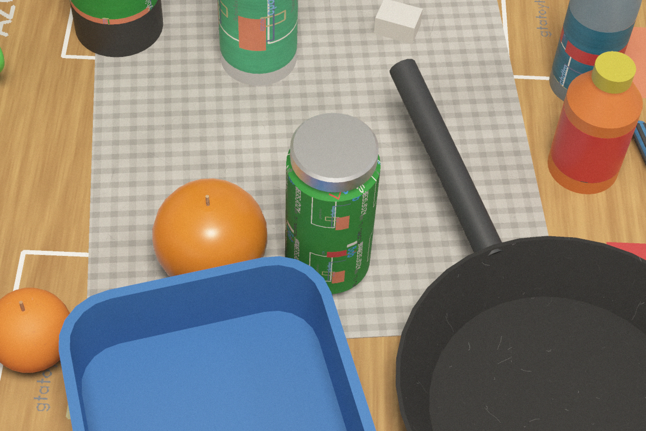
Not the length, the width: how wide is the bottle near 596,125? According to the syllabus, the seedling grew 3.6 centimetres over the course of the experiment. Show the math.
Depth ≈ 95.6 cm
Edge pixels: (562, 109), (632, 134)
Size in pixels = √((632 - 562)² + (134 - 109)²) = 74 px
Focal length ≈ 1260 px
Actual size = depth × size in pixels / focal length = 95.6 × 74 / 1260 = 5.6 cm
